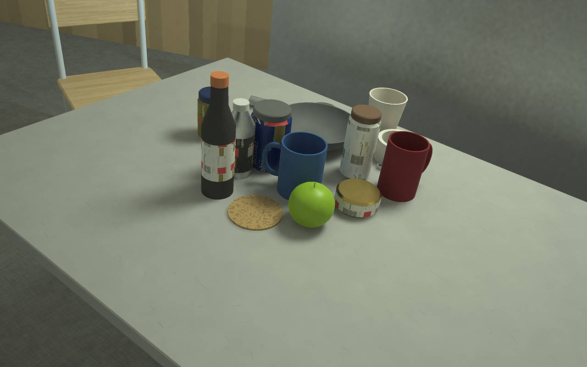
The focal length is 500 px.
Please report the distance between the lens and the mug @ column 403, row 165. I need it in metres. 0.933
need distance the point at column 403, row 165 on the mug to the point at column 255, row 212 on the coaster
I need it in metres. 0.287
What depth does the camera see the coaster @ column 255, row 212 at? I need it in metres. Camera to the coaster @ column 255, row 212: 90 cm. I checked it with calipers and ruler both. 0.9
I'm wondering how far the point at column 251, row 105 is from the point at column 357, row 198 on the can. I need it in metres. 0.446
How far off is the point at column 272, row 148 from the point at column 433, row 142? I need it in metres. 0.429
